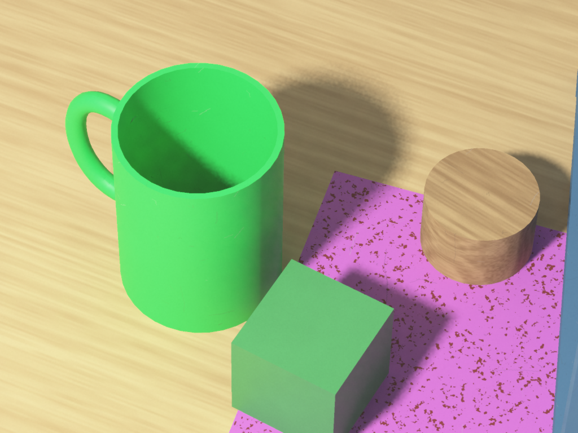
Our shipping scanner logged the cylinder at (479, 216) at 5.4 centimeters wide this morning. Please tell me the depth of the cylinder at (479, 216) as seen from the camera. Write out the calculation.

Actual size = 5.4 cm (from the question)
Edges: (423, 208), (535, 225)
Apparent size = √((535 − 423)² + (225 − 208)²) = 113 px
Focal length ≈ 2560 px
Depth = focal length × actual size ÷ apparent size = 2560 × 5.4 ÷ 113 = 122.3 cm
